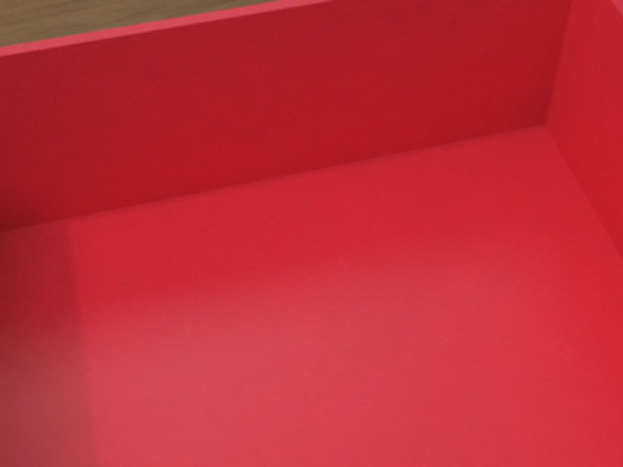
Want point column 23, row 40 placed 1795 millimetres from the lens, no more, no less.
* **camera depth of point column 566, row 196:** 367 millimetres
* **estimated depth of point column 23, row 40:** 1720 millimetres
